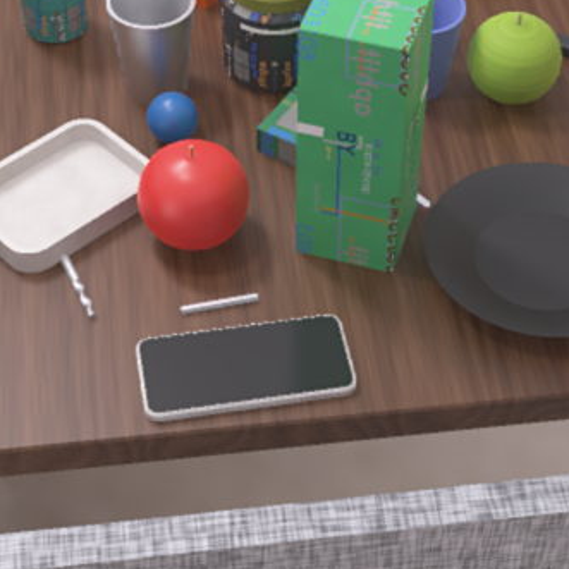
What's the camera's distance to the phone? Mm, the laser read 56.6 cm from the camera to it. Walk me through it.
Distance ≈ 56.6 cm (your figure)
Answer: 56.6 cm
